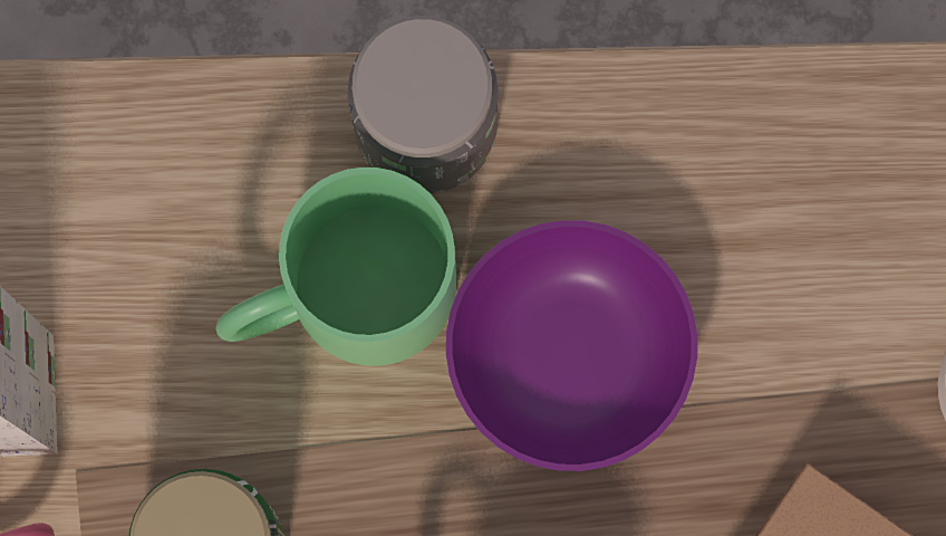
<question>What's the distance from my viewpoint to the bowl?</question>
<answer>1.63 m.</answer>
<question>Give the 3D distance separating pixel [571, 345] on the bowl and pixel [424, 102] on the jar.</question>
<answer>0.15 m.</answer>
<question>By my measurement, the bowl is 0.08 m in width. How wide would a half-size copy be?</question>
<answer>0.04 m.</answer>
